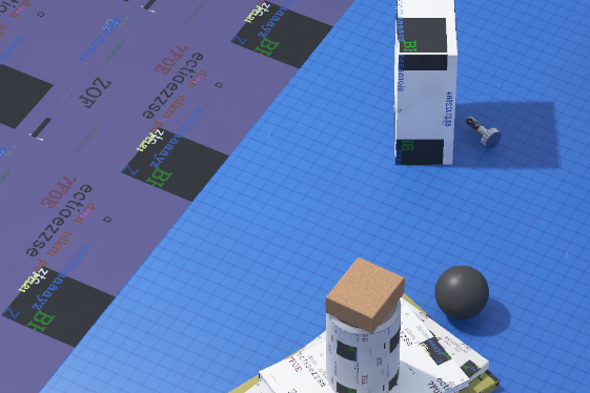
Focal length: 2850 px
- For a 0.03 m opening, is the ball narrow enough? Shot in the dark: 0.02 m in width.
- no
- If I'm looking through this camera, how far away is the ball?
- roughly 2.94 m
